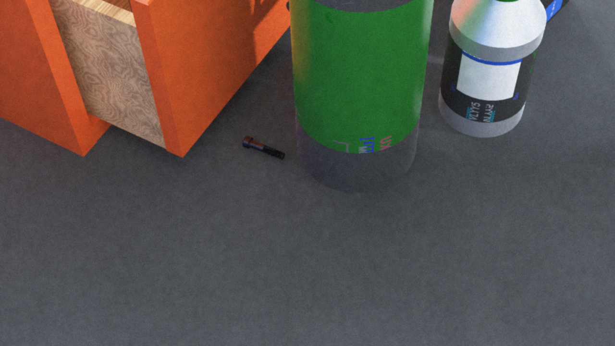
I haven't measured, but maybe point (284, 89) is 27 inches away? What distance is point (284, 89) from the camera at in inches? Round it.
24
